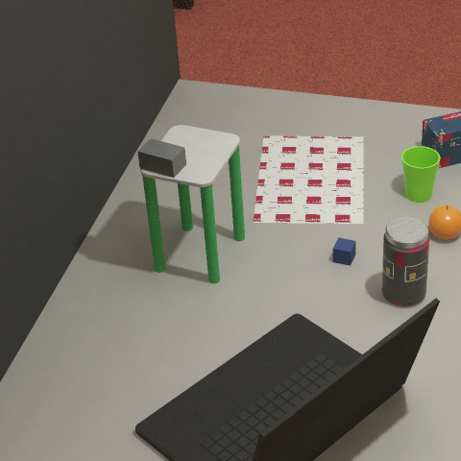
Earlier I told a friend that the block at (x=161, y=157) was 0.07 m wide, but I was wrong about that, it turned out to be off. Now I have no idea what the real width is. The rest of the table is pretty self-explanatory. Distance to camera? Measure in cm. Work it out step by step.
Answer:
True span ≈ 5.4 cm
Endpoints: (157, 173), (165, 142)
Span in pixels = sqrt((165 - 157)^2 + (173 - 142)^2) = 32 px
Focal length ≈ 1150 px
Depth = focal length * true span / span in pixels = 1150 * 5.4 / 32 = 194.1 cm
